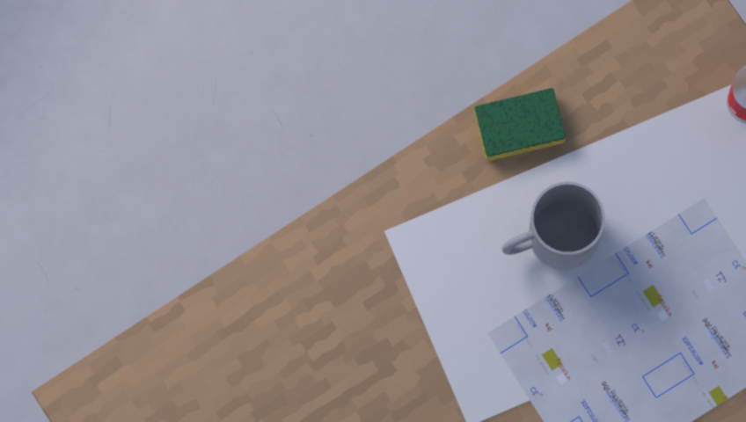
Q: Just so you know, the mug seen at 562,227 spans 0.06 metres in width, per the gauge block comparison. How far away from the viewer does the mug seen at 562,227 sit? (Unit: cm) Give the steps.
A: True span = 6.0 cm (your figure)
Edges: (531, 215), (601, 236)
Span in the image = sqrt((601 - 531)^2 + (236 - 215)^2) = 73 px
Focal length: about 2620 px
Distance from the camera = focal length * true span / span in the image = 2620 * 6.0 / 73 = 215.3 cm
